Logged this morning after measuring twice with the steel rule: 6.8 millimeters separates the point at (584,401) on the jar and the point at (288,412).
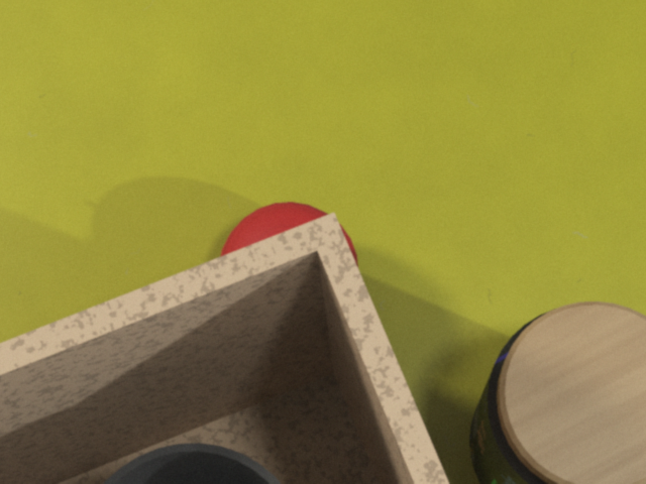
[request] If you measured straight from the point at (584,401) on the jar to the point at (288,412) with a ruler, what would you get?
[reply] I think there's been a mix-up: it looks like 181 millimeters, not 6.8 millimeters.
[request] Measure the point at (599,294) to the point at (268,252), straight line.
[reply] 266 millimeters
